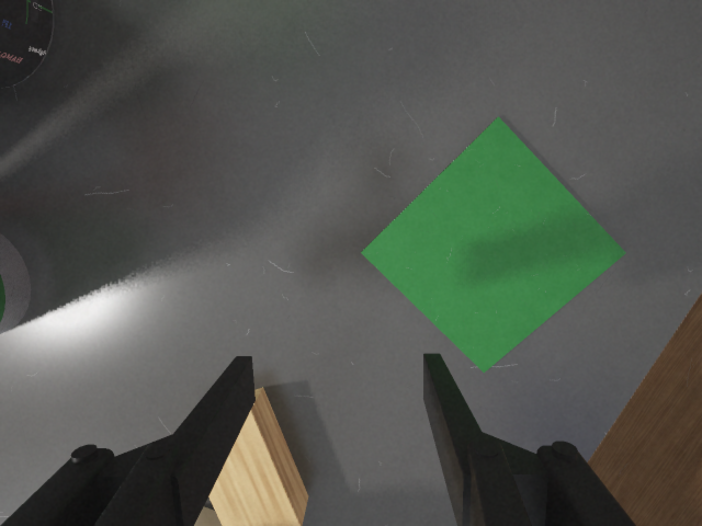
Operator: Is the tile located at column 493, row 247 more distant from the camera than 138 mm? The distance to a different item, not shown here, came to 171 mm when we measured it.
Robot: Yes
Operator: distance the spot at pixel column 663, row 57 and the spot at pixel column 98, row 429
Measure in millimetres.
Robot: Approximately 319 mm
